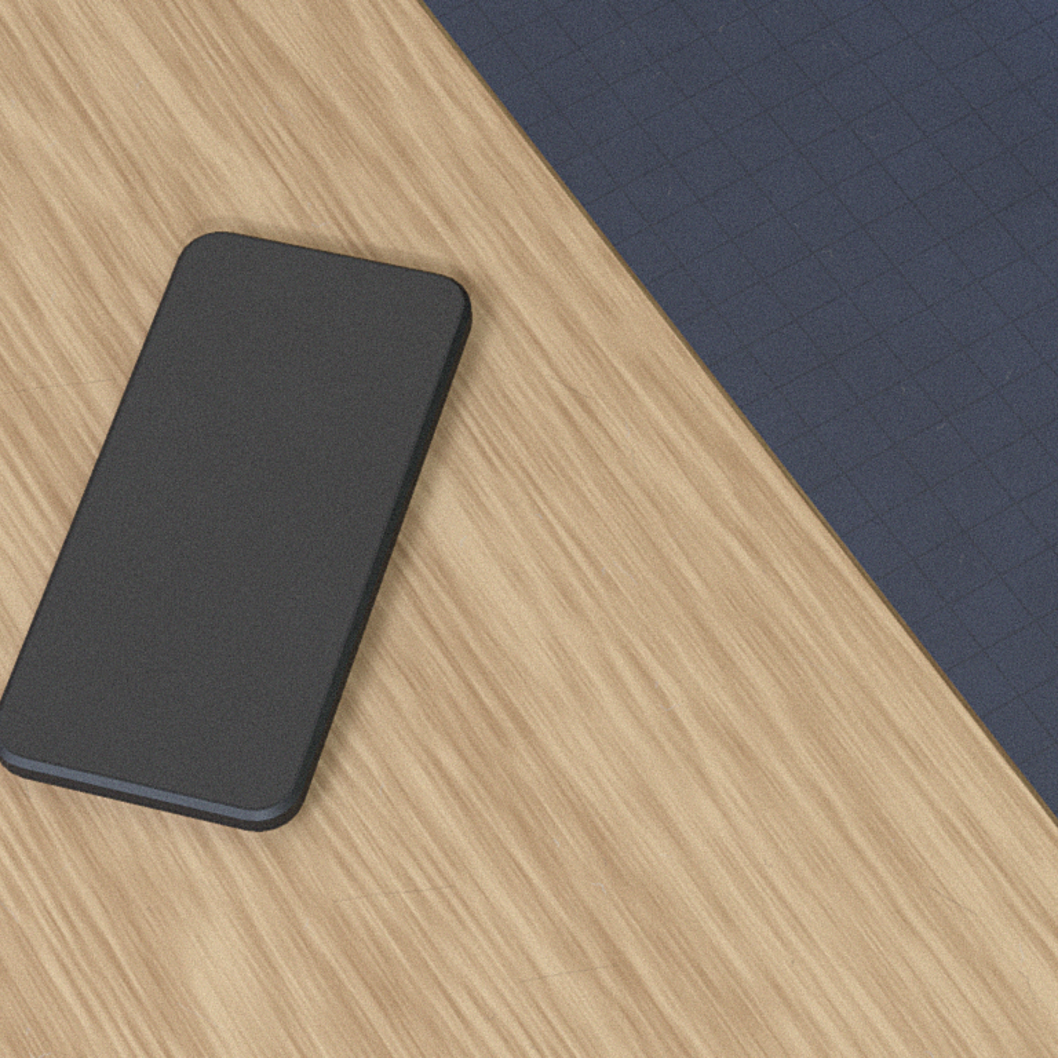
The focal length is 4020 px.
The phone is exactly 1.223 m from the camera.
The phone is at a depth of 1.223 m.
